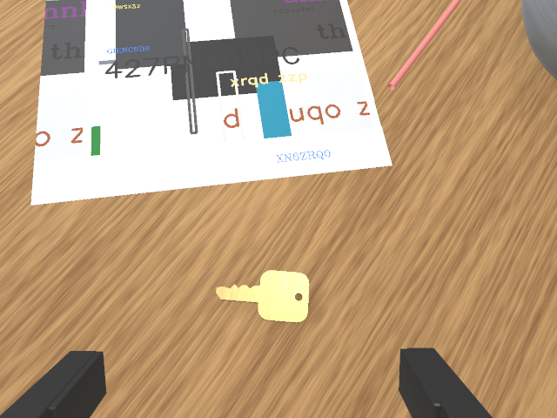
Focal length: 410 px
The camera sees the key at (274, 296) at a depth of 8 inches.
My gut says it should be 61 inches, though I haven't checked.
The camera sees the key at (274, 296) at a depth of 8 inches.
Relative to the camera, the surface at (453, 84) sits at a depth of 11 inches.
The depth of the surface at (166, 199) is 9 inches.
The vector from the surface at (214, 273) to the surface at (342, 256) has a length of 3 inches.
